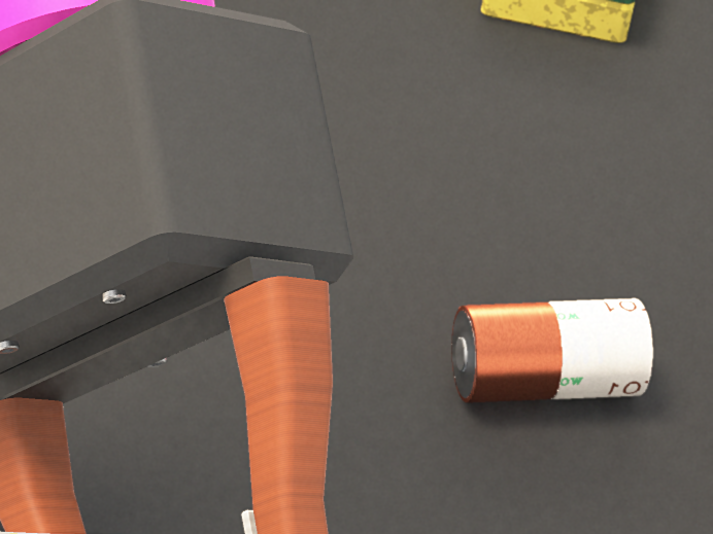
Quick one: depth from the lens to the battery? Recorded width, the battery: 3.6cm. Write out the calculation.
True size = 3.6 cm (from the question)
Edges: (549, 302), (553, 398)
Size in the image = sqrt((553 - 549)^2 + (398 - 302)^2) = 96 px
Focal length: about 3280 px
Depth = focal length * true size / size in the image = 3280 * 3.6 / 96 = 123.0 cm
